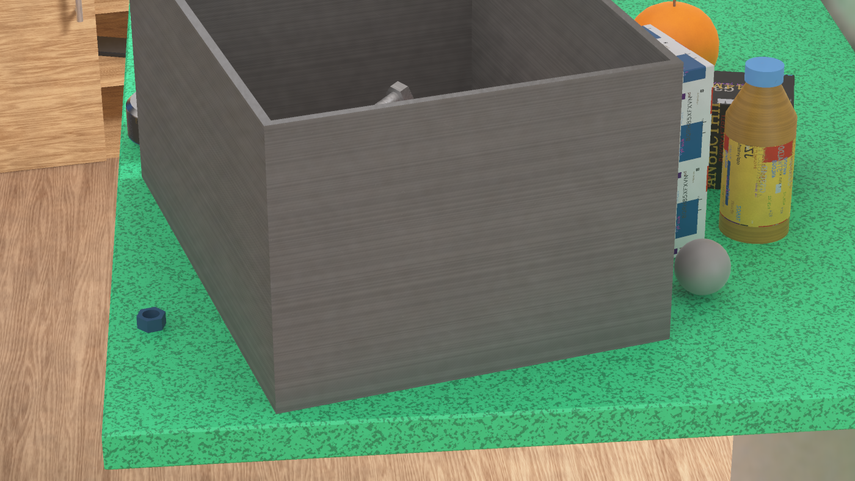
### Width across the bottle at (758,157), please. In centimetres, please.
6 centimetres

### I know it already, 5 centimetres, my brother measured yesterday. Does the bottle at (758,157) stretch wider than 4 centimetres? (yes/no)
yes

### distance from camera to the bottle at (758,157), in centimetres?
159 centimetres

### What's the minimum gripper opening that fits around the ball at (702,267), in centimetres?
4 centimetres

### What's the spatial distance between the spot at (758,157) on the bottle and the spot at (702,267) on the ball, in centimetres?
11 centimetres

